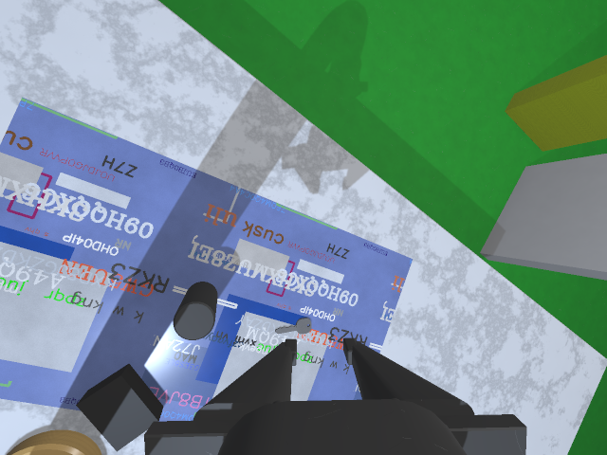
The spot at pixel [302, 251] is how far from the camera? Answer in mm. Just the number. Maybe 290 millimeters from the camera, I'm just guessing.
333

